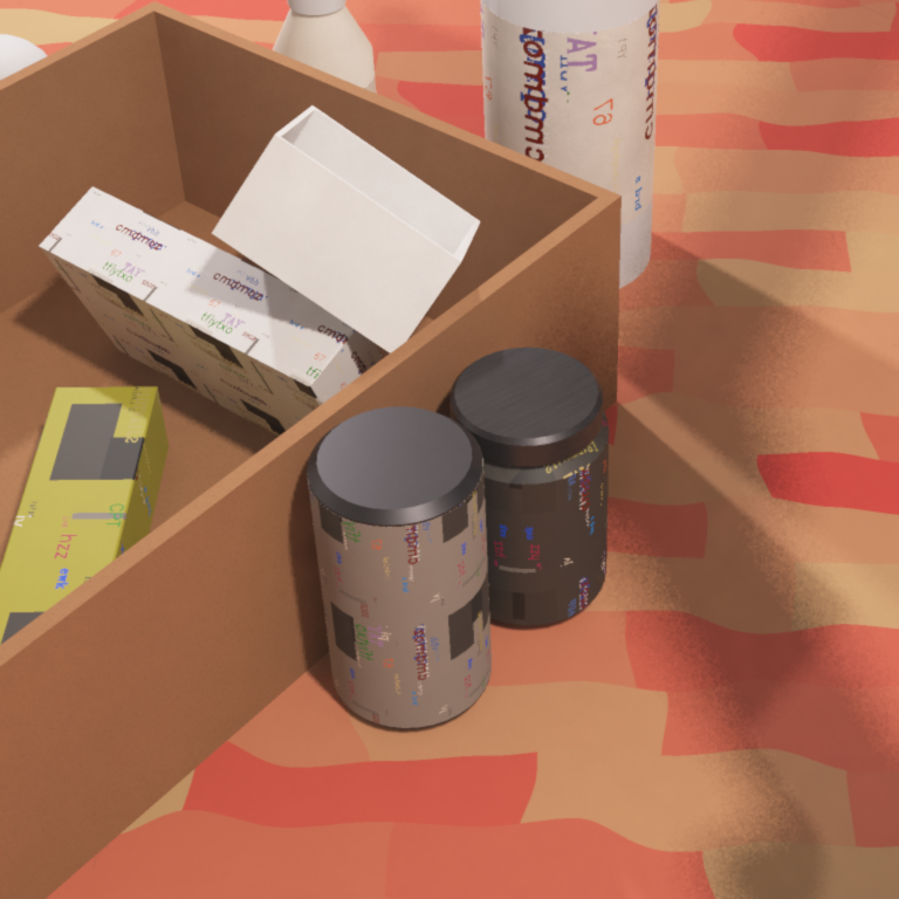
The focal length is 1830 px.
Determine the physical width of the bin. 9.1 cm
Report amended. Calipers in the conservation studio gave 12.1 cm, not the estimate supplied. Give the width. 12.1 cm
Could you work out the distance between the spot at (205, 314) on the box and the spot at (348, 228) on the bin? 12.2 cm
